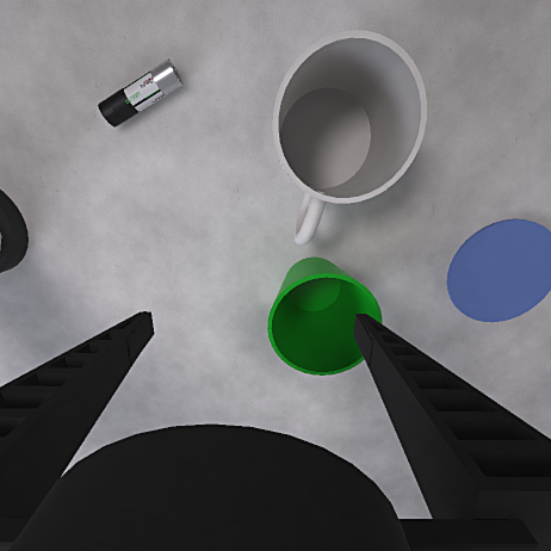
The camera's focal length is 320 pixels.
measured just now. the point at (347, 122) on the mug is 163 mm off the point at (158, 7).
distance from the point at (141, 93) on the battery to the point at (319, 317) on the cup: 234 mm
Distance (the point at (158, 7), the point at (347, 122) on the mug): 163 mm
